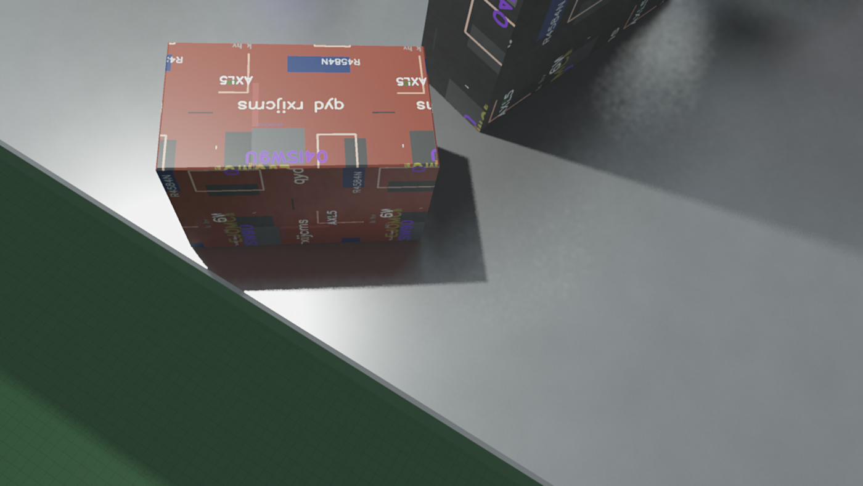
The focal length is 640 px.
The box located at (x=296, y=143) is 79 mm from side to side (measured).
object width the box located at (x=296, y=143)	79 mm
